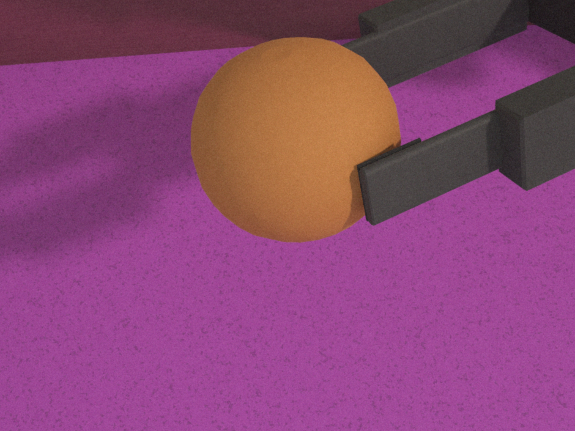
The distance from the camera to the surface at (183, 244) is 57cm.
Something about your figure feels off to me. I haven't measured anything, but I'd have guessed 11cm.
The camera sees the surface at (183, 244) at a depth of 57cm.
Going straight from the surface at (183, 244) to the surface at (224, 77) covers 29cm.
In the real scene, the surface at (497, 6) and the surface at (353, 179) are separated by 13cm, point to point.
